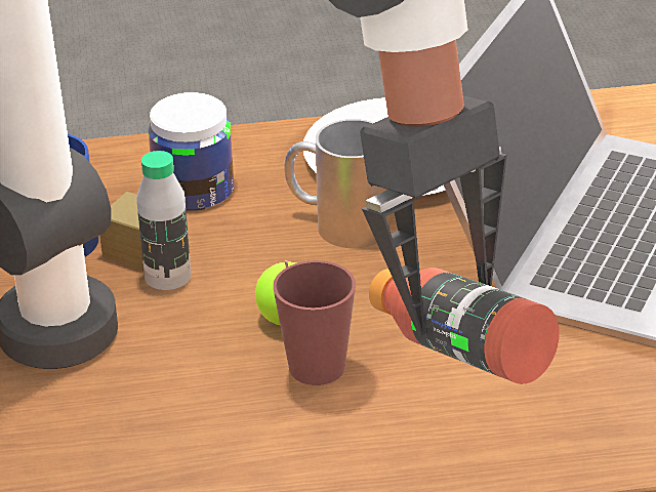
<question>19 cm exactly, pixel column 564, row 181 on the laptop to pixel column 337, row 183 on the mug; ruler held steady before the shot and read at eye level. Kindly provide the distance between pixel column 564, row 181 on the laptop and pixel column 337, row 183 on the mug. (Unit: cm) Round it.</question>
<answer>19 cm.</answer>
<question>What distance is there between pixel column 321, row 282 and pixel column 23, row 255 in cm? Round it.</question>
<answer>Roughly 20 cm.</answer>
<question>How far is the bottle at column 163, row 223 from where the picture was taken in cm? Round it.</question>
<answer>Roughly 124 cm.</answer>
